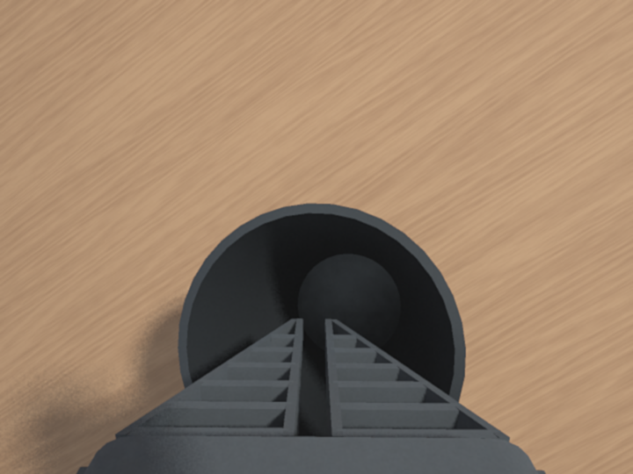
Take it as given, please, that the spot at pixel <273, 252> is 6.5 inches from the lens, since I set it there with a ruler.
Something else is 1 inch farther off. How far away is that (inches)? 7.5 inches.
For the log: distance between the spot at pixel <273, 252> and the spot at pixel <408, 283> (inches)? About 2.3 inches.
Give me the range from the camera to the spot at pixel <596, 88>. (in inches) About 8.3 inches.
